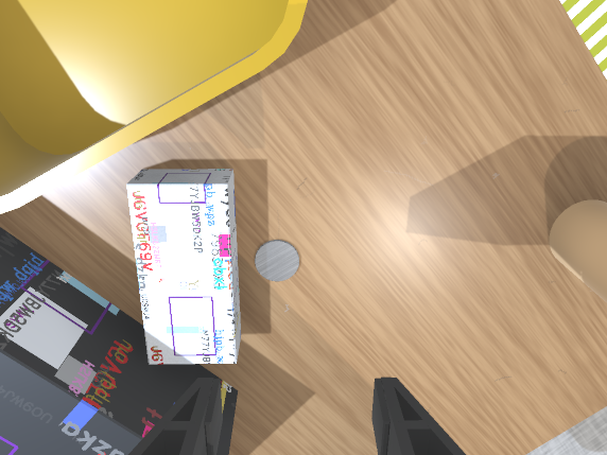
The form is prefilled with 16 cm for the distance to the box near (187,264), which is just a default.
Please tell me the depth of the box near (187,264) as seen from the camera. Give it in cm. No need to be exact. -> 25 cm.
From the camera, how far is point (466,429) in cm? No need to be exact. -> 33 cm.
